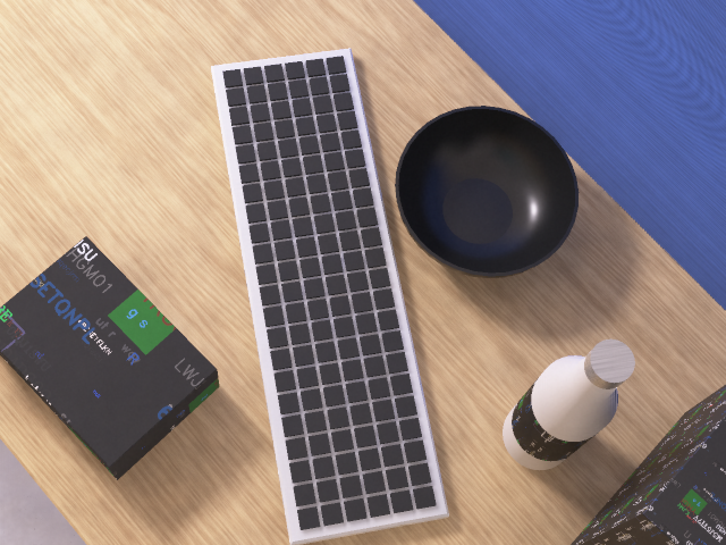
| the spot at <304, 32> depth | 113 cm. |
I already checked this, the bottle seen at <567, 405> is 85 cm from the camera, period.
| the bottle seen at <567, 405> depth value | 85 cm. |
